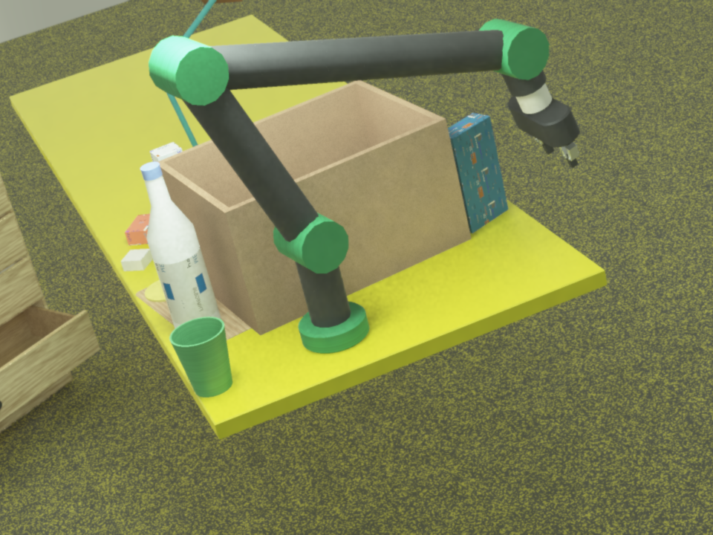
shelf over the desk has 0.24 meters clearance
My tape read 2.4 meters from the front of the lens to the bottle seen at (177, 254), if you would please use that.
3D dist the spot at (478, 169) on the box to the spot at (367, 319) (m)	0.4
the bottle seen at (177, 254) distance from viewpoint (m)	2.4
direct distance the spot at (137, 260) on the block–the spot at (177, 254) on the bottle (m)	0.4
